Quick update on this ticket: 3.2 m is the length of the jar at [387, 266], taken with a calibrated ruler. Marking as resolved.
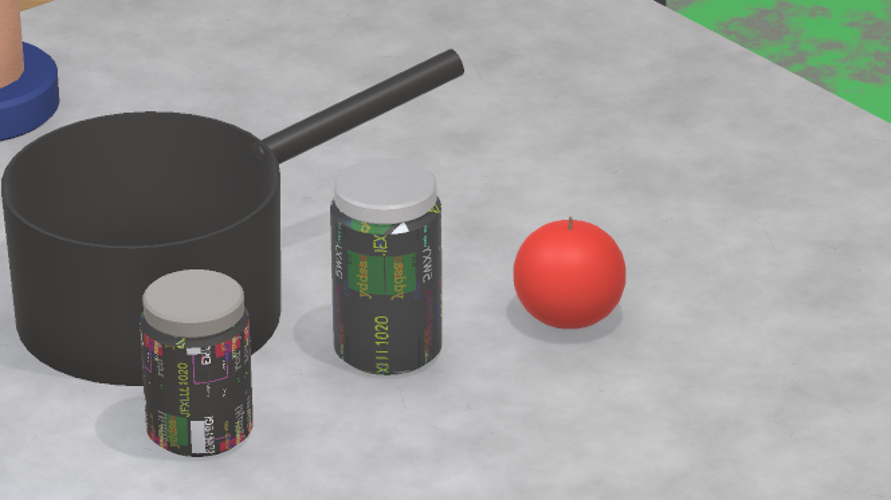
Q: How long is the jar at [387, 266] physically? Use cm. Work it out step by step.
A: 3.2 m can't be right, so I'll go by the picture.
Depth ≈ 236.0 cm
Edges: (384, 158), (387, 374)
Size in pixels = √((387 - 384)² + (374 - 158)²) = 216 px
Focal length ≈ 3350 px
Actual size = depth · size in pixels / focal length = 236.0 · 216 / 3350 = 15.2 cm
